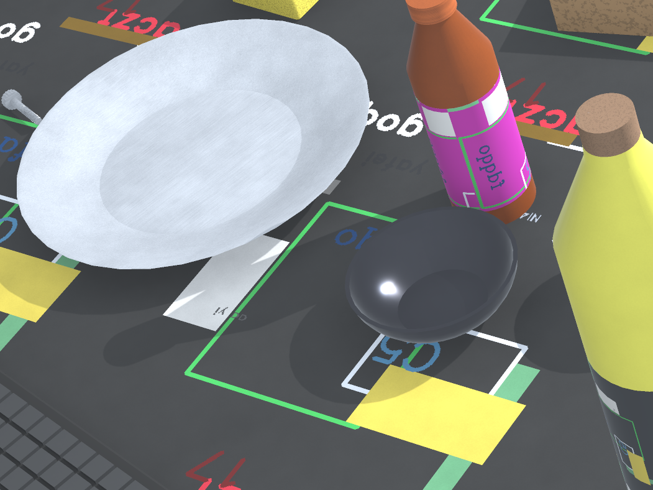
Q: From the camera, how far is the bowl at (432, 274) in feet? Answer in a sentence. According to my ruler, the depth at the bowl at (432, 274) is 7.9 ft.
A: The bowl at (432, 274) is at a depth of 7.9 ft.
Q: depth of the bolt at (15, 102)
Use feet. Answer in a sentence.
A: The distance from the camera to the bolt at (15, 102) is 9 ft.
